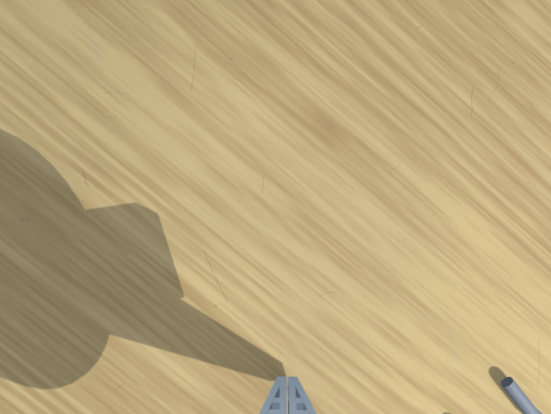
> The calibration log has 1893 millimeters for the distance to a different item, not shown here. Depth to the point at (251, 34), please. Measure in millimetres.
163 millimeters
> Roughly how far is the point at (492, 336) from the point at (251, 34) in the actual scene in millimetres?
154 millimeters
